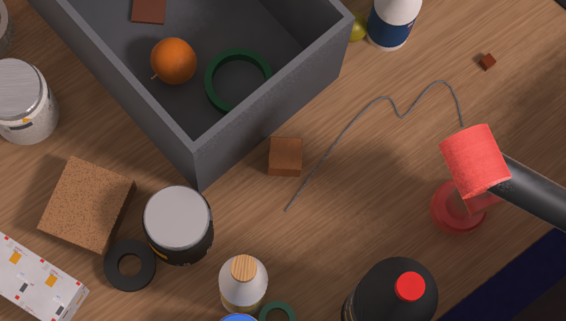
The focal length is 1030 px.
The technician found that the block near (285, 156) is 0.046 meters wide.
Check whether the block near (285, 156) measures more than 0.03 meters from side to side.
Yep.

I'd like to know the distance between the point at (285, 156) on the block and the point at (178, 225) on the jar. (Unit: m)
Straight line: 0.2 meters.

